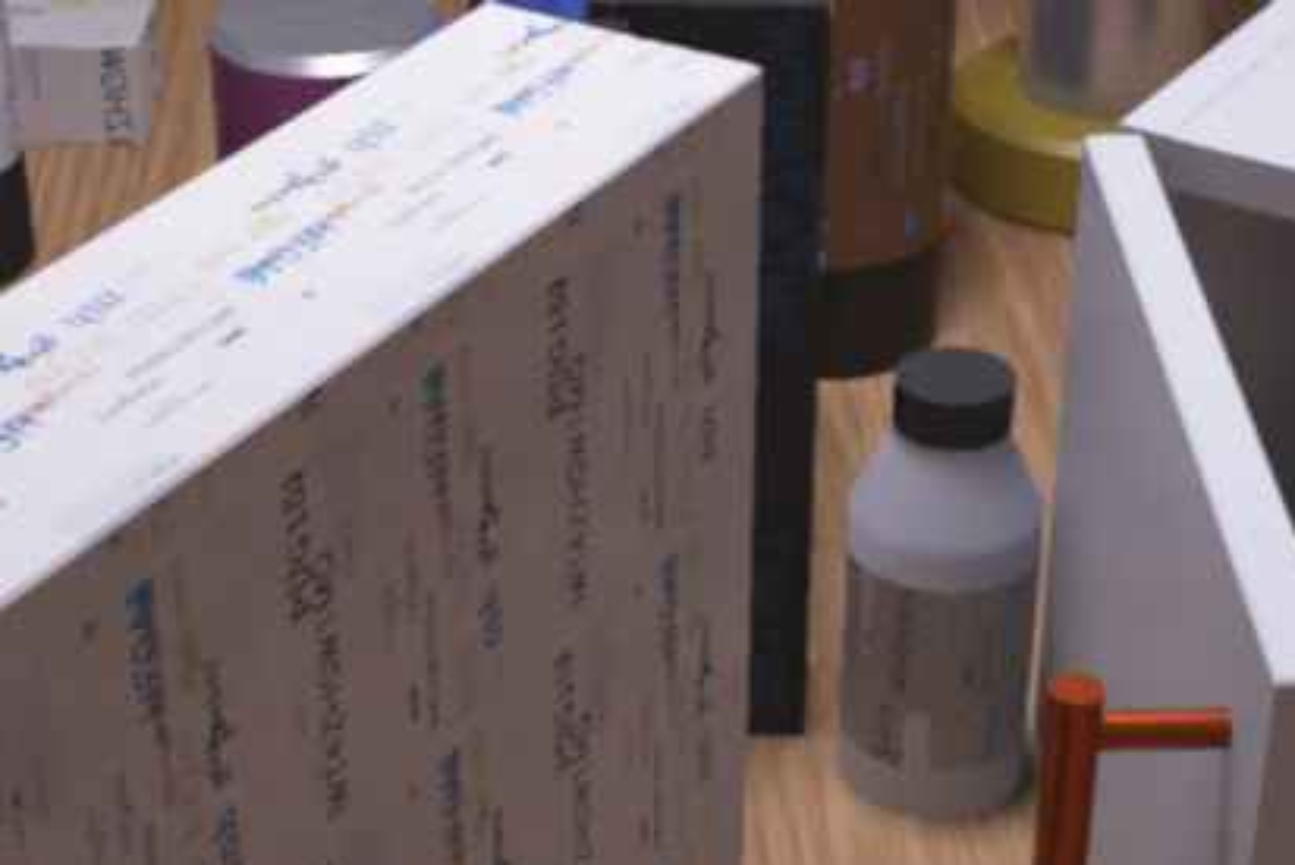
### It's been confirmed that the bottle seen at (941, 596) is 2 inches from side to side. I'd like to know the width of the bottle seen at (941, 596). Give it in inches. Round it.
2

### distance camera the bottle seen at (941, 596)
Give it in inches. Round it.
33

